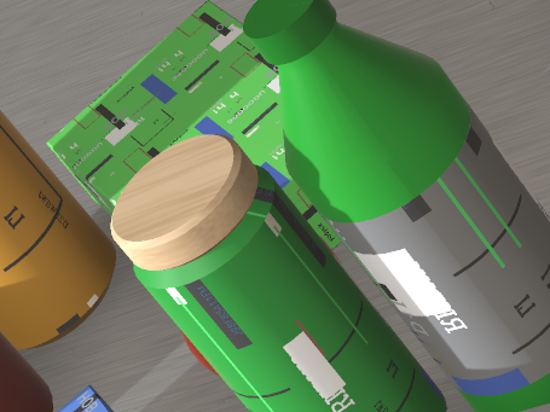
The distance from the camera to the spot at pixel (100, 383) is 127.8 centimeters.
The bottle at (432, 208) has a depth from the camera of 104.3 centimeters.
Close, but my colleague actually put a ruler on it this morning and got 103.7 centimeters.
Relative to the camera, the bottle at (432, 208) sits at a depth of 103.7 centimeters.
